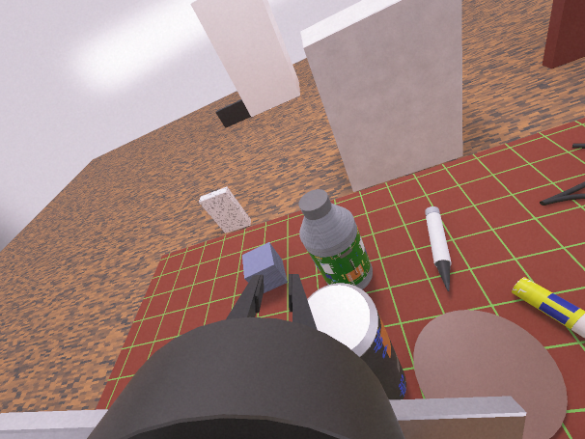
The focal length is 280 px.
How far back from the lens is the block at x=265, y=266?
35.5 centimeters.
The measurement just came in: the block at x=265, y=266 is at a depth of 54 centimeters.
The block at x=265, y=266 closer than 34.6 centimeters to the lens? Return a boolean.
False
